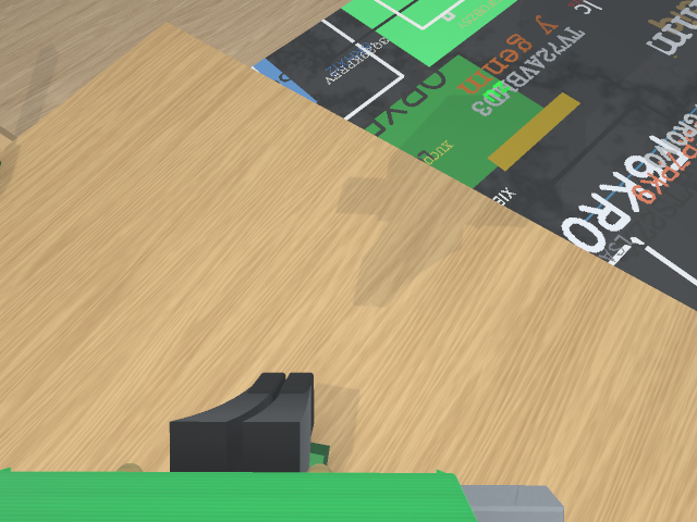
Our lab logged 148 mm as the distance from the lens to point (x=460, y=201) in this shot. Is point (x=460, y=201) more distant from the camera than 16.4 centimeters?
No
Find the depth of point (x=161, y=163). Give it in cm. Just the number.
16.9
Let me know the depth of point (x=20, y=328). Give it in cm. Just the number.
14.2
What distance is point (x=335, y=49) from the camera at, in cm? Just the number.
19
